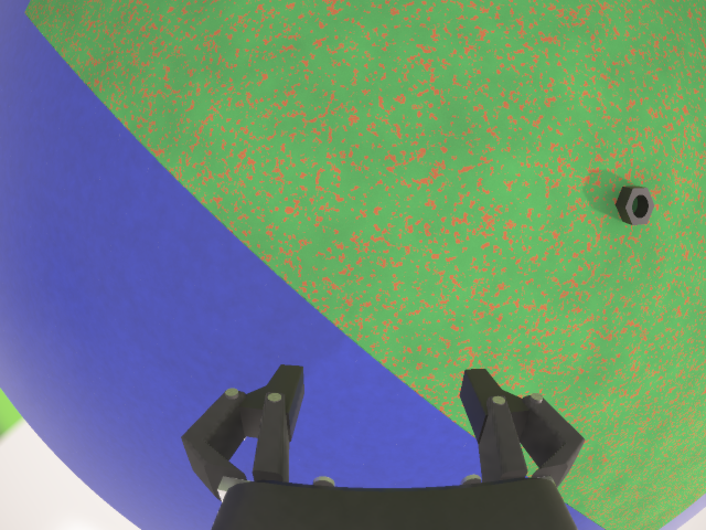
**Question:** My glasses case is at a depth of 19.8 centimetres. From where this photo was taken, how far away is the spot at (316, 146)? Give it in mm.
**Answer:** Around 207 mm.

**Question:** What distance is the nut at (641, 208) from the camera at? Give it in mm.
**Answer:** Looks like 179 mm.

